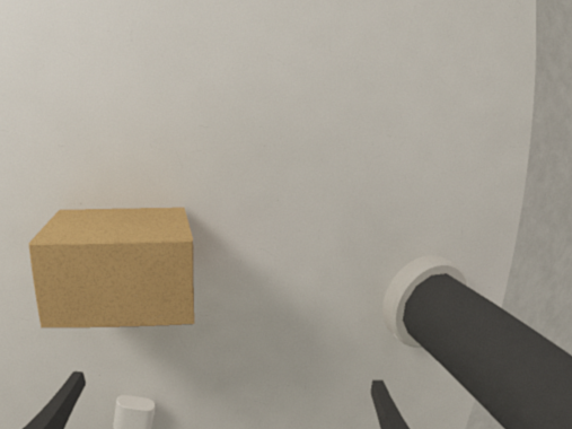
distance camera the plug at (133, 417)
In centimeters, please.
~32.6 cm

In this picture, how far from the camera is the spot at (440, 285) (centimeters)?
~35.4 cm

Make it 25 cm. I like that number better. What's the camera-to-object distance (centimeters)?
~35.4 cm

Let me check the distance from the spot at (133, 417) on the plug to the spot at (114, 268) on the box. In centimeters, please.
~17.7 cm

